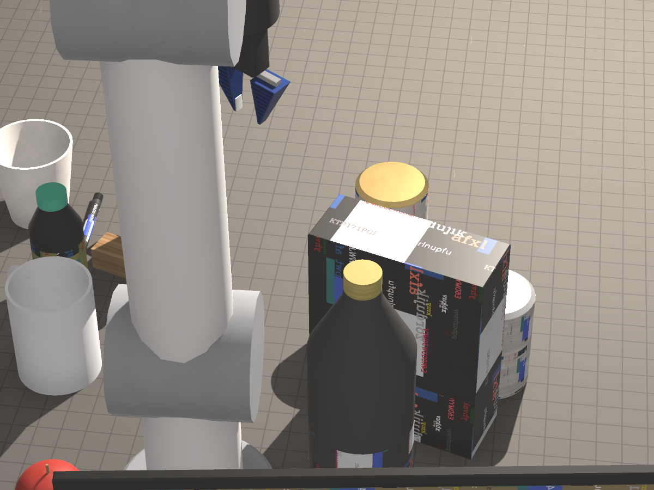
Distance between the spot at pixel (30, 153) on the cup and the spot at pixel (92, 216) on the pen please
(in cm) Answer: 10 centimeters.
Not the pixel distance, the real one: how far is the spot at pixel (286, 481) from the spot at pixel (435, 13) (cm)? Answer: 127 centimeters.
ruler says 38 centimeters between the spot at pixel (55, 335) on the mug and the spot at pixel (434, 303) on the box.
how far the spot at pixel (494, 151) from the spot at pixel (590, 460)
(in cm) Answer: 50 centimeters.
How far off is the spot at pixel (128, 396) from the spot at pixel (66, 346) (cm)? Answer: 27 centimeters.
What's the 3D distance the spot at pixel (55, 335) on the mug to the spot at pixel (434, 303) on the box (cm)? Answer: 38 centimeters.
